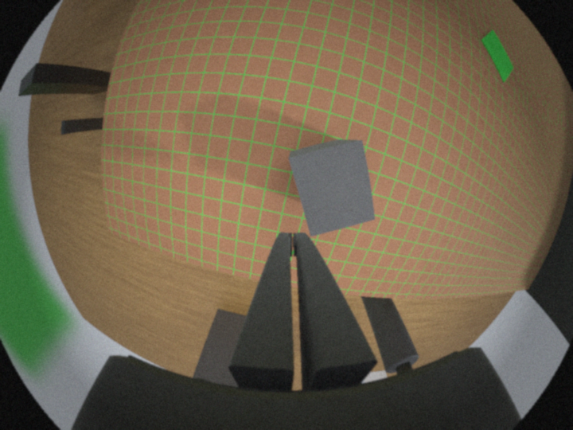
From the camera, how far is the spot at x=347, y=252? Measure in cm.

20.4cm

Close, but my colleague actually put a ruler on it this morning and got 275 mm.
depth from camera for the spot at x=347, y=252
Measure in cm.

27.5cm

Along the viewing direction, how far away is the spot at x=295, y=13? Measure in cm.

15.1cm

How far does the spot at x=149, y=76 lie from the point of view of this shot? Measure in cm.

18cm

